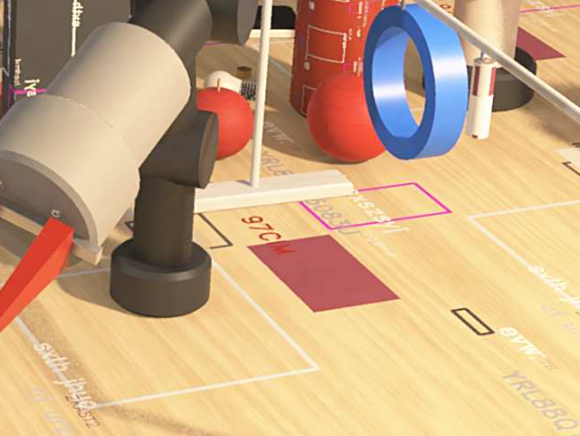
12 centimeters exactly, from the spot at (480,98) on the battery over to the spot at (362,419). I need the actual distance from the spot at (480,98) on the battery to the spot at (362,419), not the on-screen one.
12 centimeters
